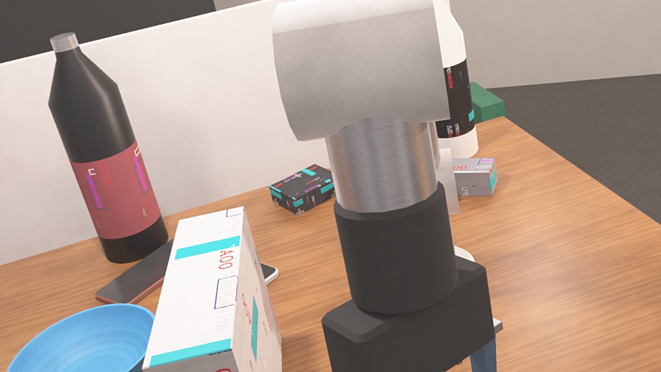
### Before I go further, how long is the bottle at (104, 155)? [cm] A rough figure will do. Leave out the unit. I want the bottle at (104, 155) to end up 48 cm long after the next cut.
32

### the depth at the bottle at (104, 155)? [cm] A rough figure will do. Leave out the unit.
94

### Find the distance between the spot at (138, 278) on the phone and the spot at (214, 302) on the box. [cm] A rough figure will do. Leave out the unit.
41

